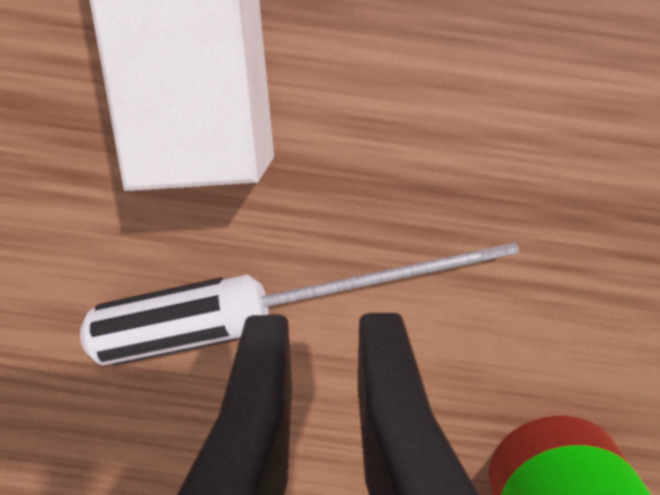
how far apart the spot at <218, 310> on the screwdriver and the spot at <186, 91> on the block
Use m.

0.062

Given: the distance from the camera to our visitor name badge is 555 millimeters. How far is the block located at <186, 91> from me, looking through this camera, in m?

0.125

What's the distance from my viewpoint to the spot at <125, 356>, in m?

0.166

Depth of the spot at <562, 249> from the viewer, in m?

0.172

